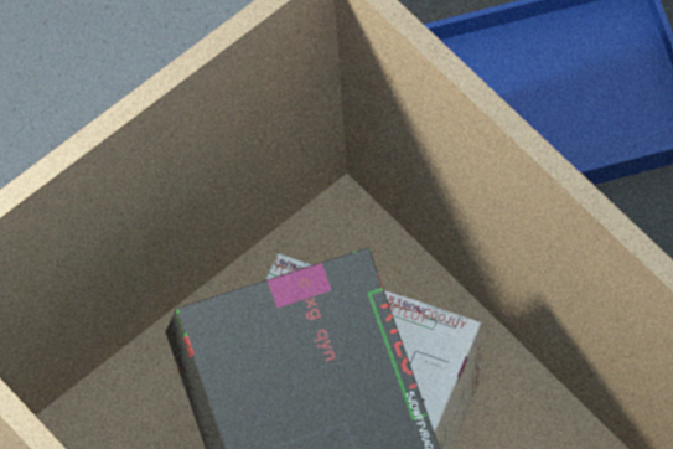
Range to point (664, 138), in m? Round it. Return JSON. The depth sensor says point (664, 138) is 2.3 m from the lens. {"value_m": 2.3}
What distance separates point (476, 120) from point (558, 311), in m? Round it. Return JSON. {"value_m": 0.2}
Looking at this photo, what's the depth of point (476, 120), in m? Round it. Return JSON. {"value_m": 2}
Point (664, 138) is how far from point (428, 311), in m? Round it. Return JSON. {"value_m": 0.3}
